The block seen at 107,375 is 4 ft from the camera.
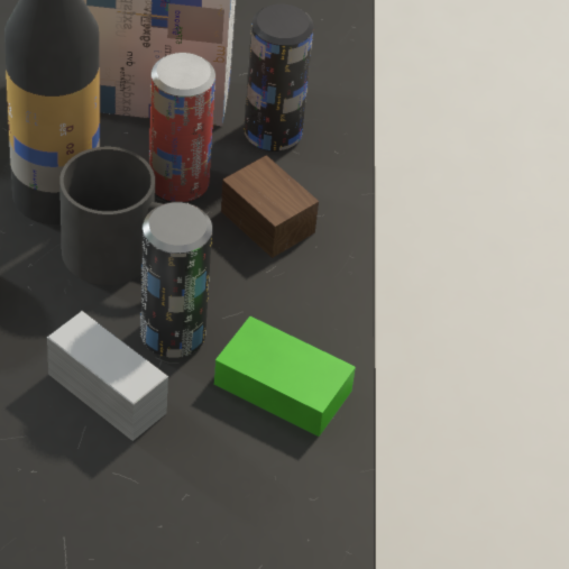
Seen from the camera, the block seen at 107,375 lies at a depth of 4 ft.
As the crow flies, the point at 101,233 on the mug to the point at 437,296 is 3 ft.
